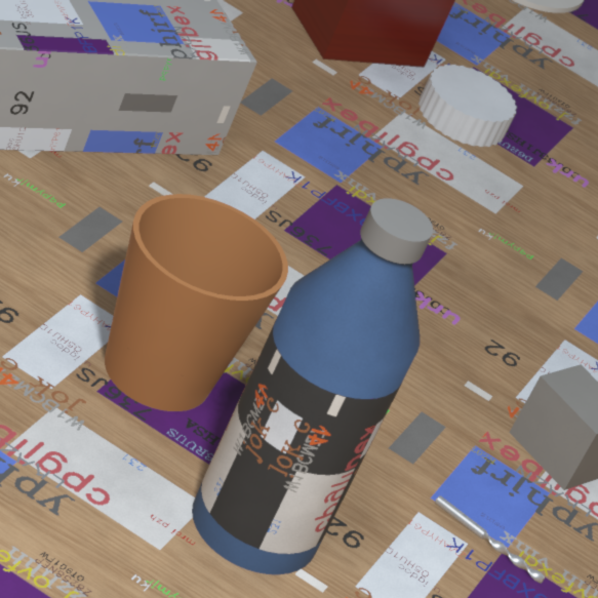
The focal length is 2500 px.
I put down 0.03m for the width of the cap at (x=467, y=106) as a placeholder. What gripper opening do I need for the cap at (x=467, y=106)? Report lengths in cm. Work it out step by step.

Depth ≈ 158.1 cm
Edge pixels: (426, 85), (508, 126)
Size in the image = √((508 - 426)² + (126 - 85)²) = 92 px
Physical size = depth × size in the image / focal length = 158.1 × 92 / 2500 = 5.8 cm
